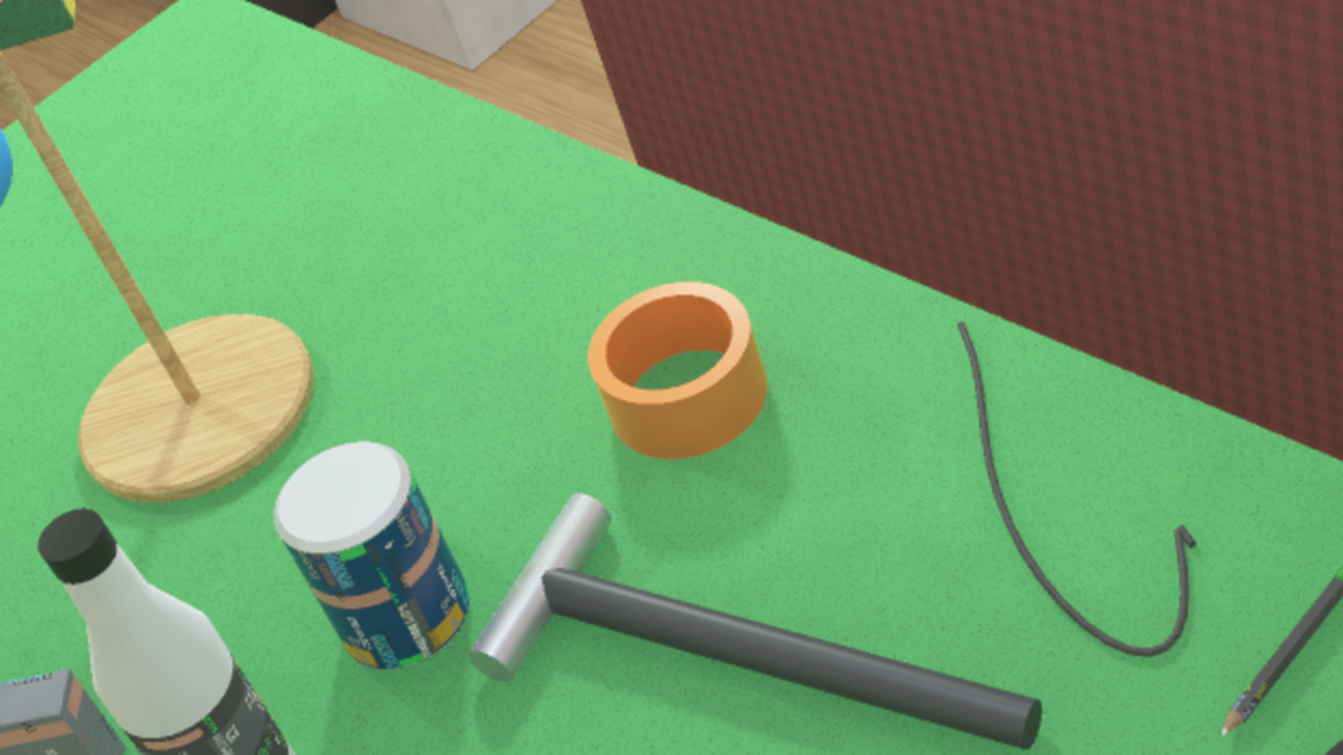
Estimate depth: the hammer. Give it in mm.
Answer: About 1103 mm.
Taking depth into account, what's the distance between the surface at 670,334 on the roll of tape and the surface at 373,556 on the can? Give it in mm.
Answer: About 255 mm.
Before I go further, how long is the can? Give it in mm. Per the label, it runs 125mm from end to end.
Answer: 125 mm.
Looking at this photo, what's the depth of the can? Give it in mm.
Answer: About 1105 mm.
